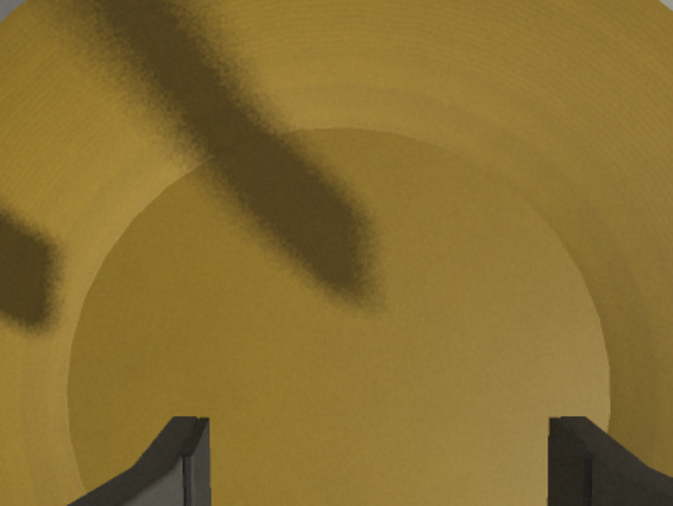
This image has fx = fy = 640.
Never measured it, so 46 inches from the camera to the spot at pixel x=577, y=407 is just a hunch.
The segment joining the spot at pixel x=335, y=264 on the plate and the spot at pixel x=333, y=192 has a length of 0.6 inches.
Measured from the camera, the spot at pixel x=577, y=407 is 5.9 inches away.
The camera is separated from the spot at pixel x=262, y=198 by 5.5 inches.
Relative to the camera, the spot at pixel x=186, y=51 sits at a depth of 5.1 inches.
